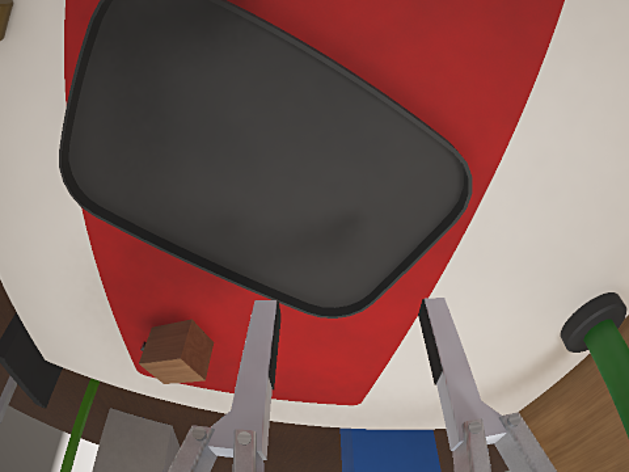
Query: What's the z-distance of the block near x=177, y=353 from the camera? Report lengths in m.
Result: I'd say 0.263 metres.
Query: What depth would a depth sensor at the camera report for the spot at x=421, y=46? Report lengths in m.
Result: Estimated at 0.154 metres.
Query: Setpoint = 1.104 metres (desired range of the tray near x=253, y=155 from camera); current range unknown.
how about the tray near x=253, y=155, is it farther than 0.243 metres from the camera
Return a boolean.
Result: false
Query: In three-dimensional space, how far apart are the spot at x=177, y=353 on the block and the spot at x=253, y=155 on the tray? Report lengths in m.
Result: 0.181 metres
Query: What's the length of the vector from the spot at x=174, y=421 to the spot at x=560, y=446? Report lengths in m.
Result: approx 2.577 metres
